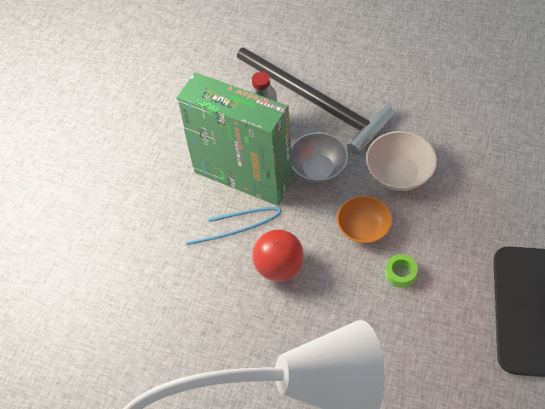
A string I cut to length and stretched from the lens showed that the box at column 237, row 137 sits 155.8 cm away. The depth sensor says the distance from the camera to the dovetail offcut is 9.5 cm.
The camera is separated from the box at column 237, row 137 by 155.8 cm.
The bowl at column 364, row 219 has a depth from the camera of 166.2 cm.
